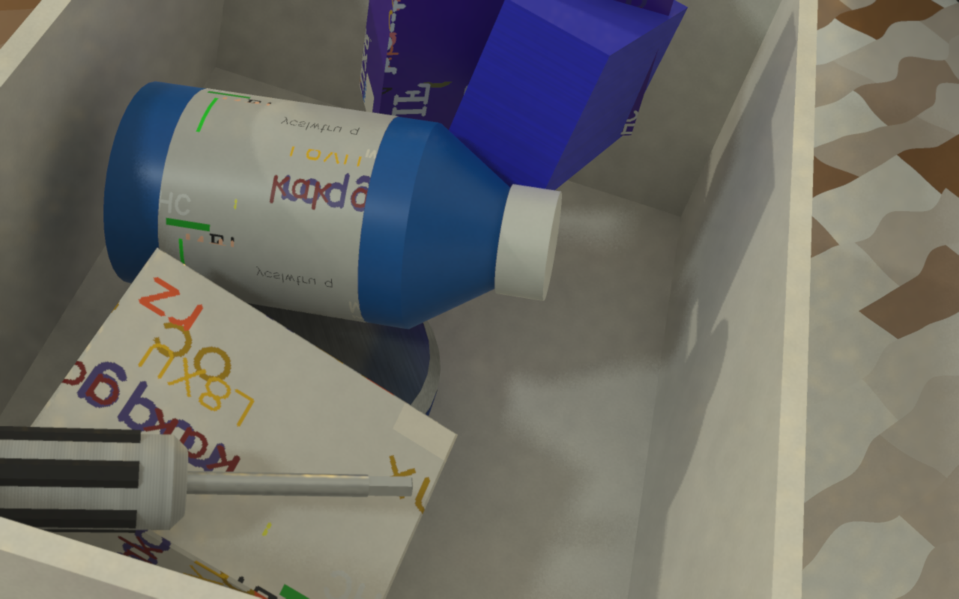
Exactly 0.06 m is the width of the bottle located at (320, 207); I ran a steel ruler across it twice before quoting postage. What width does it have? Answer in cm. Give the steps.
Actual size ~ 6.0 cm, as given
There's nothing to calculate: the width is 6.0 cm.
